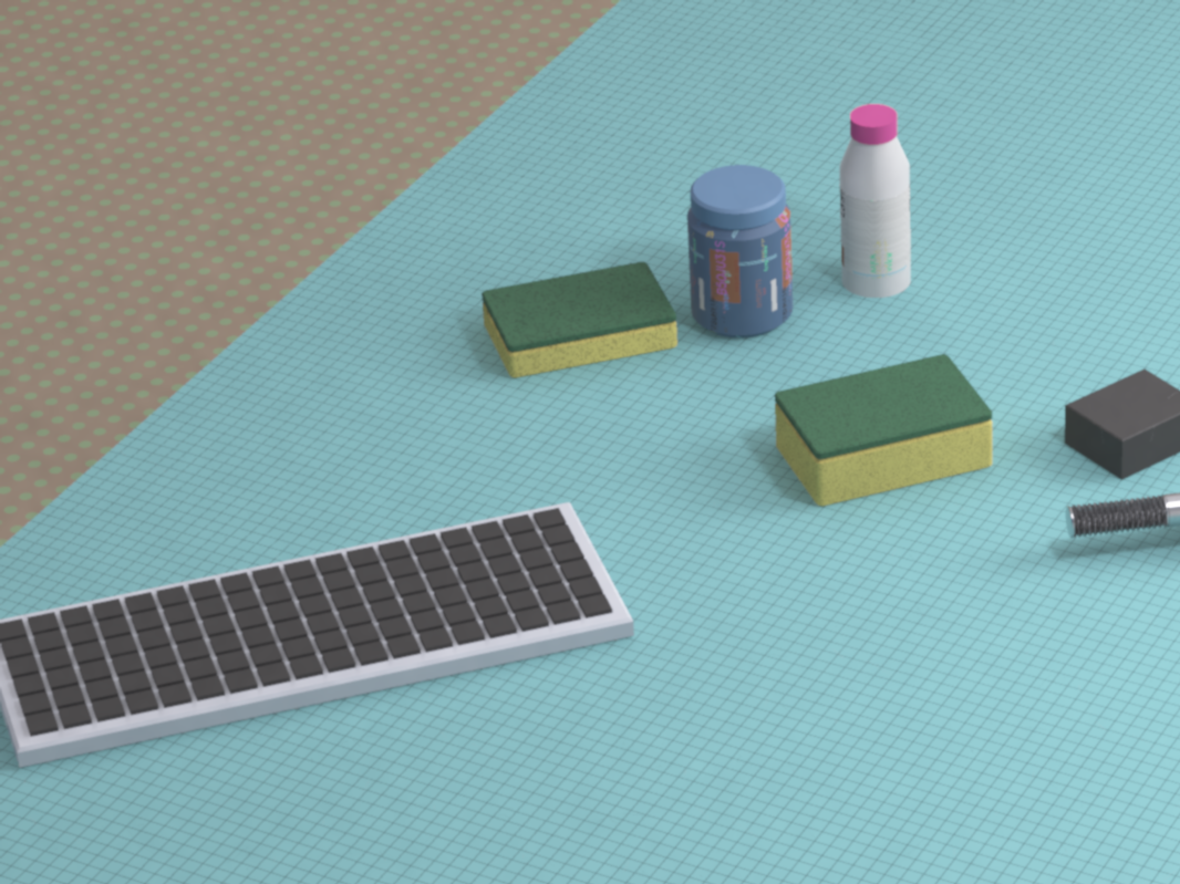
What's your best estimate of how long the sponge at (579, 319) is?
0.12 m.

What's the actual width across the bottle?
0.04 m.

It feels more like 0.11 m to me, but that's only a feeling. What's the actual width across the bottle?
0.04 m.

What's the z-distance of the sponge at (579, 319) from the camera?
2.83 m.

